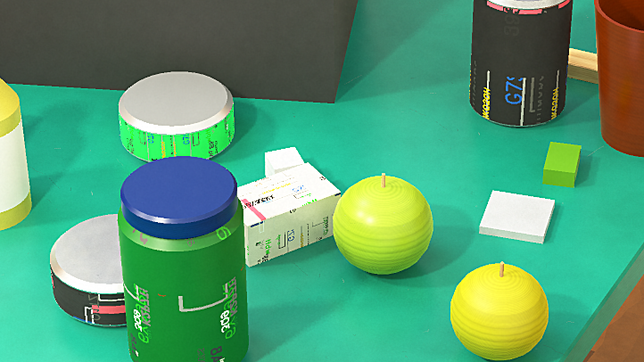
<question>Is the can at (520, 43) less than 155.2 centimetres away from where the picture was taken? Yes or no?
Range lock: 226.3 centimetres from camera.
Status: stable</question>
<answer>no</answer>
